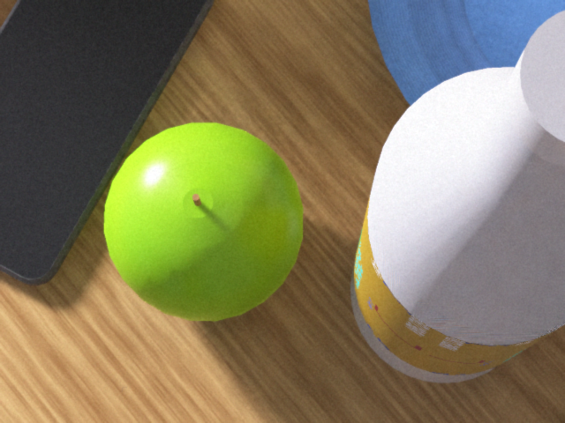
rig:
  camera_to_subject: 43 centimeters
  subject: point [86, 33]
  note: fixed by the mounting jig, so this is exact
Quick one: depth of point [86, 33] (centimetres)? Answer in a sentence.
It's 43 centimeters away.
